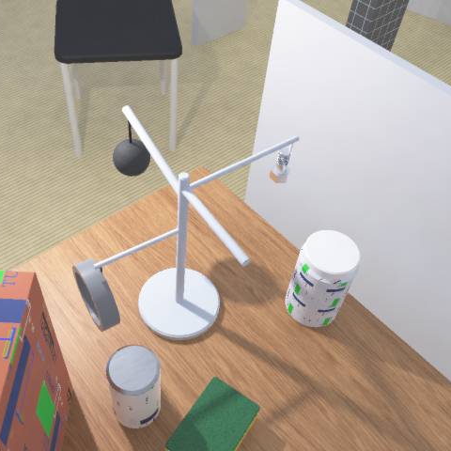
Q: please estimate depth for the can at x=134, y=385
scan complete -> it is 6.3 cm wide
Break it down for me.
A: Real size ≈ 6.3 cm (your figure)
Endpoints: (108, 386), (160, 386)
Size in the image = 160 - 108 = 52 px
Focal length ≈ 530 px
Depth = focal length × real size / size in the image = 530 × 6.3 / 52 = 64.2 cm
